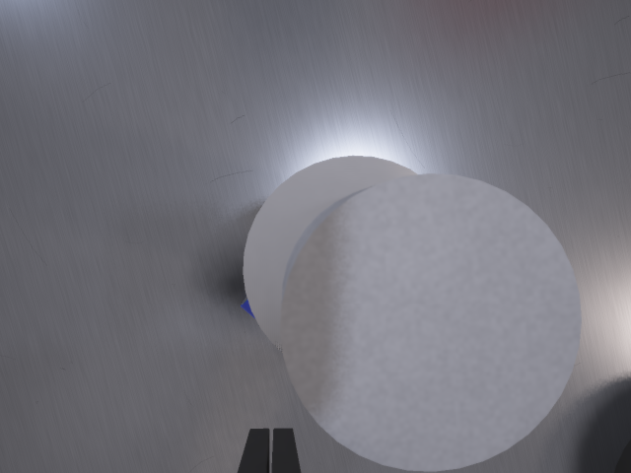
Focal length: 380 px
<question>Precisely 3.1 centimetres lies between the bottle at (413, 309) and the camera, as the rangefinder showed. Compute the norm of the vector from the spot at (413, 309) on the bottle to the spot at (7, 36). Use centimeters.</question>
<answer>Approximately 17.1 centimetres.</answer>
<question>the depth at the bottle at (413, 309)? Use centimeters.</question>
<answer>3.1 centimetres.</answer>
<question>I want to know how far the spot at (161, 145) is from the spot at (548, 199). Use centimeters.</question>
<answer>Approximately 14.4 centimetres.</answer>
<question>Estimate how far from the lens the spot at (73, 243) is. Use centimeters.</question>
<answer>Approximately 13.3 centimetres.</answer>
